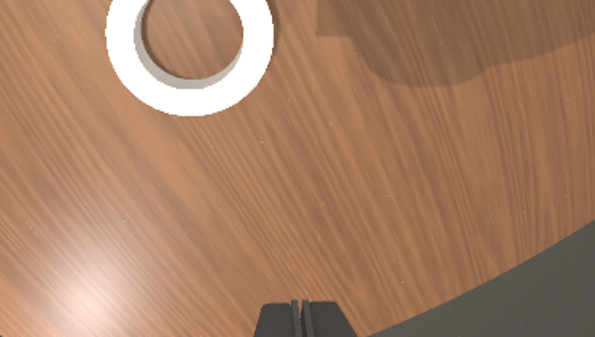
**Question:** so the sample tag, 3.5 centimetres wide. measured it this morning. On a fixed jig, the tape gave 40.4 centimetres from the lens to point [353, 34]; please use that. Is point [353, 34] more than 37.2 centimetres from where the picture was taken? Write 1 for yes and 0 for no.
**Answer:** 1

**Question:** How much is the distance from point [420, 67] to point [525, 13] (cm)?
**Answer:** 13.5 centimetres

